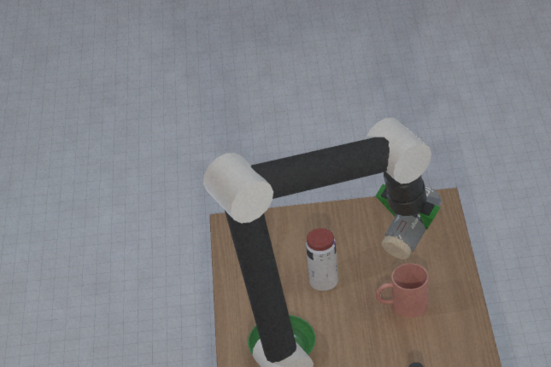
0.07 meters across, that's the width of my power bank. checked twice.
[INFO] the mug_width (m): 0.09
